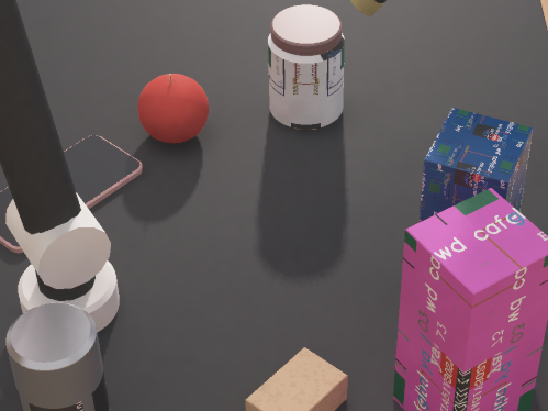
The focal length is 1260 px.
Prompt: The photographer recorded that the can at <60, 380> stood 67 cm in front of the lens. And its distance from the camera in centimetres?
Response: 67 cm

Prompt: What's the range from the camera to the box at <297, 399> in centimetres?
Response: 72.4 cm

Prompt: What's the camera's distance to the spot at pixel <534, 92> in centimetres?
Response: 96.5 cm

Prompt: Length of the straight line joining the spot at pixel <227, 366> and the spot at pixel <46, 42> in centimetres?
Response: 37.4 cm

